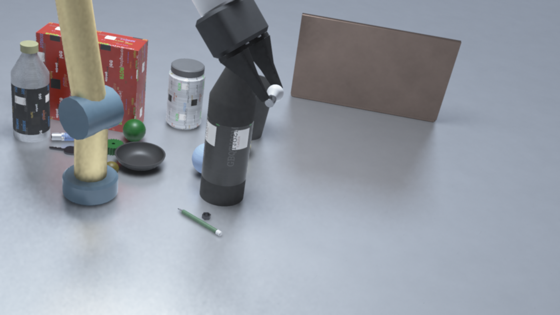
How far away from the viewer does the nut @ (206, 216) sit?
about 1.166 meters
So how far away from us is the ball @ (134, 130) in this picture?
about 1.333 meters
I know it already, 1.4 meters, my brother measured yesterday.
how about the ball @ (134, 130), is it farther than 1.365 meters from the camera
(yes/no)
yes
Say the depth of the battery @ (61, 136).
about 1.383 meters
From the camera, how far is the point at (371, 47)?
about 1.604 meters
